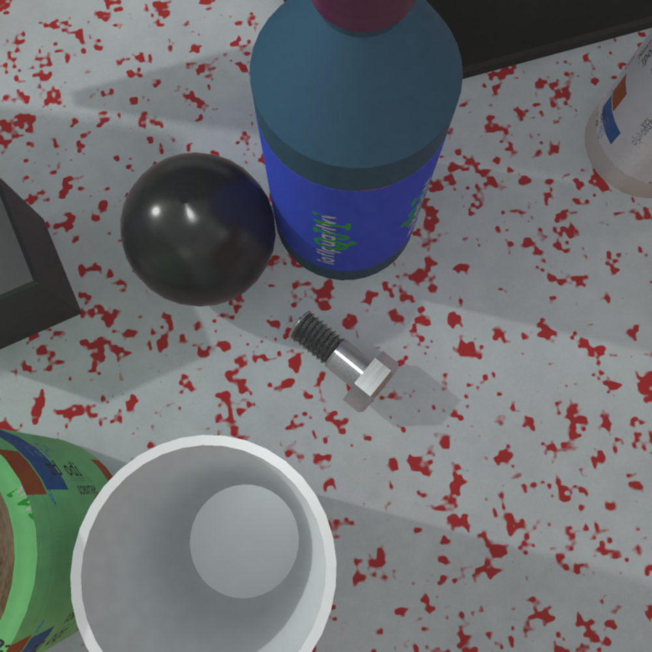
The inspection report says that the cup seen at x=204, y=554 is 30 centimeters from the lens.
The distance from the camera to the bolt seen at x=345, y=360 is 30.3 centimeters.
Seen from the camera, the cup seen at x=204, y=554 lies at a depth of 30 centimeters.
